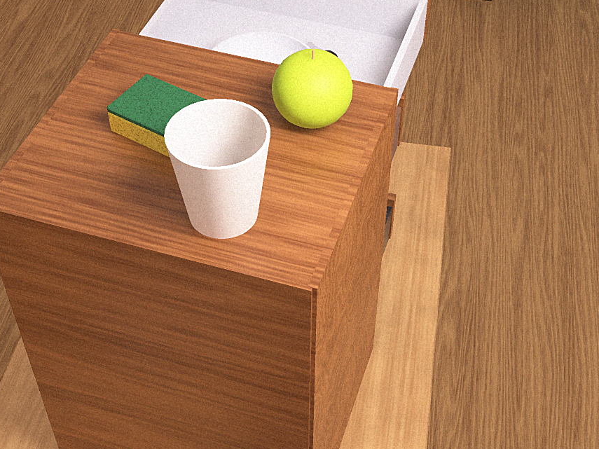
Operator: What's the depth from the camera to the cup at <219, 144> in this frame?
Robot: 878 millimetres
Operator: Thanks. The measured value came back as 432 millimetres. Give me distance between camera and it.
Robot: 432 millimetres
